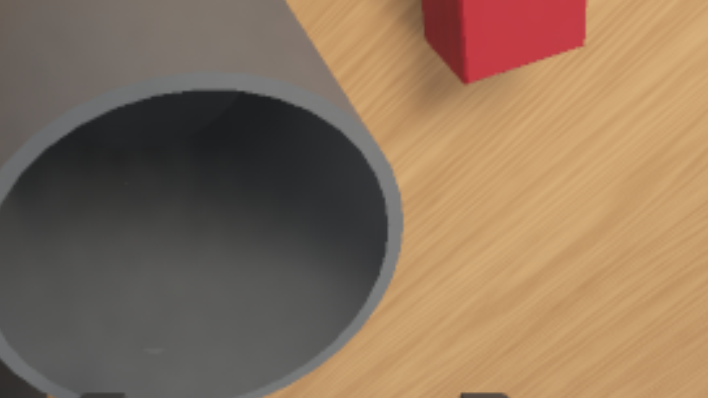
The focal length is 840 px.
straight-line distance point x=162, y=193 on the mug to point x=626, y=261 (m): 0.21
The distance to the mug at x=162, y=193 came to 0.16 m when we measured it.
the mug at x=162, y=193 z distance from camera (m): 0.16
